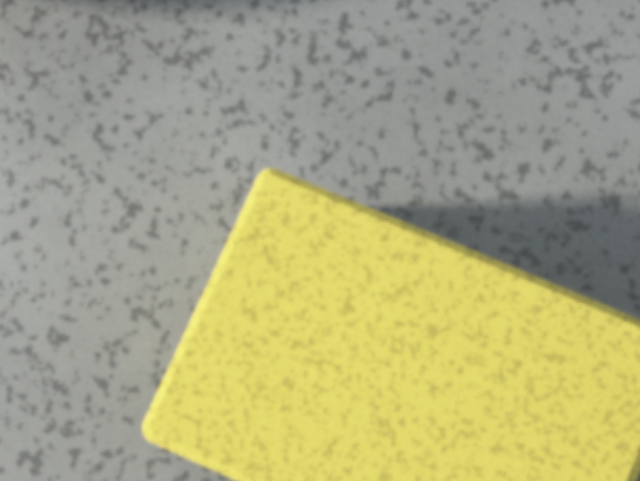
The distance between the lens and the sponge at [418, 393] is 13 inches.
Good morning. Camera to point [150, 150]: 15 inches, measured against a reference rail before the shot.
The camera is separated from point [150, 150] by 15 inches.
